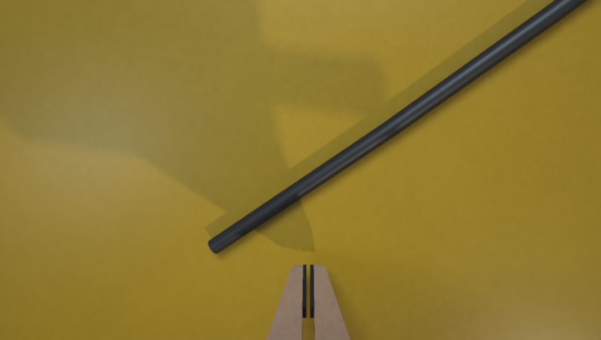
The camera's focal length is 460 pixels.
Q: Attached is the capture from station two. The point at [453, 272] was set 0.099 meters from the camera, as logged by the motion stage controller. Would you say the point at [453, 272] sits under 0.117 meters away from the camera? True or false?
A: True.
